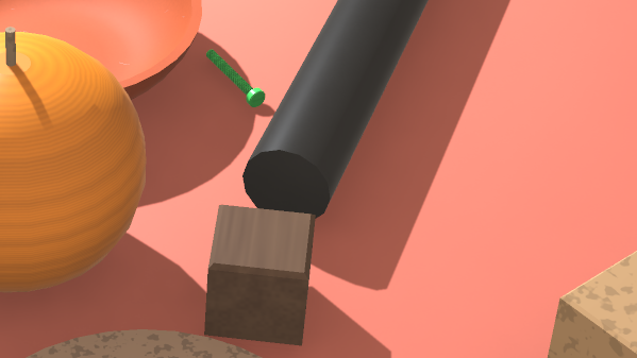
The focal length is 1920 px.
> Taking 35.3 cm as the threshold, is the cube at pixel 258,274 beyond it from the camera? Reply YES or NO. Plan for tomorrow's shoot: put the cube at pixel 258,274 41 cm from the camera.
YES.
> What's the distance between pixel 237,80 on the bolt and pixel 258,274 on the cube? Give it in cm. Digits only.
10.9
